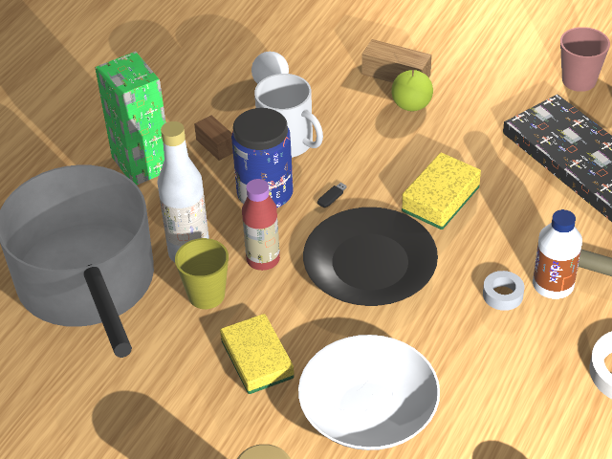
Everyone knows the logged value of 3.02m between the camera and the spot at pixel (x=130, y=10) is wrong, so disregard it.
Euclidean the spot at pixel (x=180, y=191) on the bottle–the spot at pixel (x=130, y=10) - 0.63m
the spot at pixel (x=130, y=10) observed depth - 2.25m
